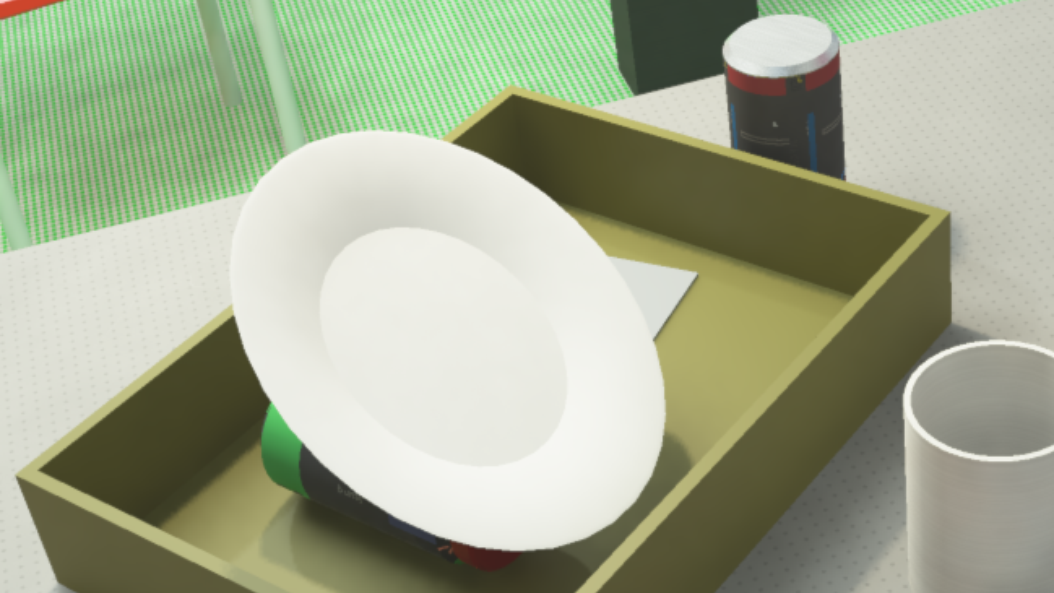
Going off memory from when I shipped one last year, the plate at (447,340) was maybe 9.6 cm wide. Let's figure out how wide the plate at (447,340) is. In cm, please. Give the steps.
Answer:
Depth: about 98.0 cm
Endpoints: (274, 167), (621, 514)
Apparent size = sqrt((621 - 274)^2 + (514 - 167)^2) = 491 px
Focal length: about 2040 px
Real size = depth * apparent size / focal length = 98.0 * 491 / 2040 = 23.6 cm
